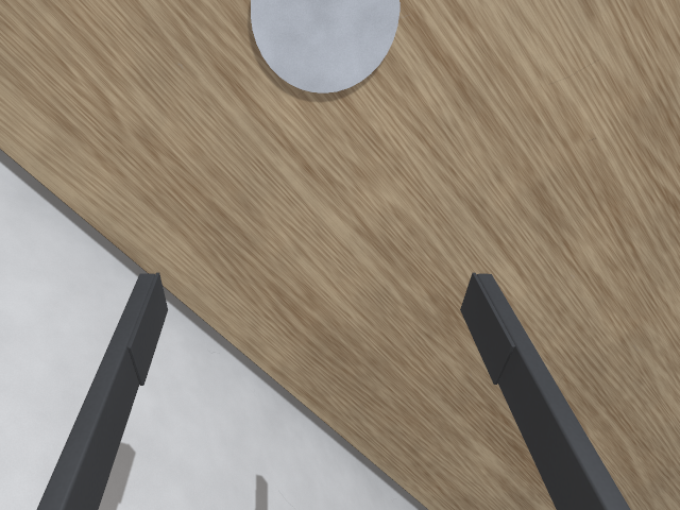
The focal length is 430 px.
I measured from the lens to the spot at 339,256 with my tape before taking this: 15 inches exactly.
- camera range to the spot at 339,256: 15 inches
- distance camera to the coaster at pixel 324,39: 12 inches
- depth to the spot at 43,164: 13 inches
